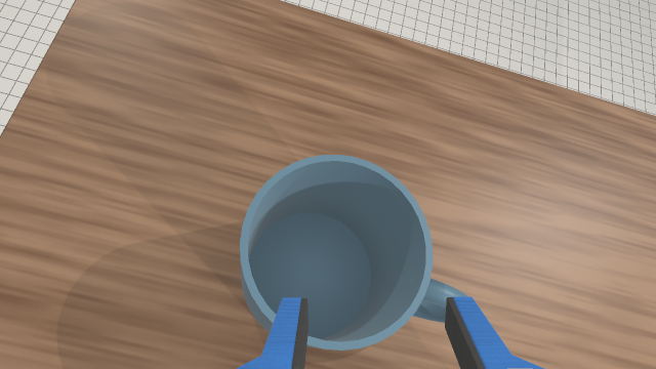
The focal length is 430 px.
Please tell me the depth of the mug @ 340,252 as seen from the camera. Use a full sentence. The camera sees the mug @ 340,252 at a depth of 25.9 centimetres.
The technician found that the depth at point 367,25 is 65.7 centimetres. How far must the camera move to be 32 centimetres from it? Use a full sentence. That comes to 33.7 centimetres.
